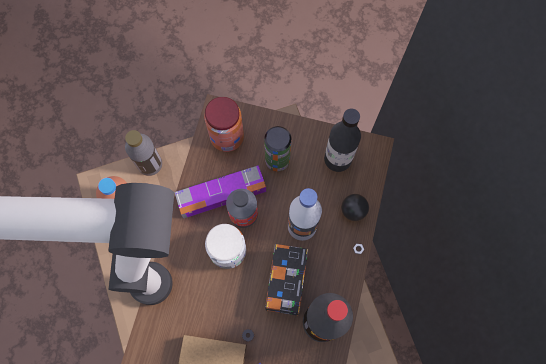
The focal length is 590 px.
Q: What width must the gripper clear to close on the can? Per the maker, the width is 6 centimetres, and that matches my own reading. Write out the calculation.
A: True size ≈ 6.0 cm (given)
So the width is 6.0 cm.
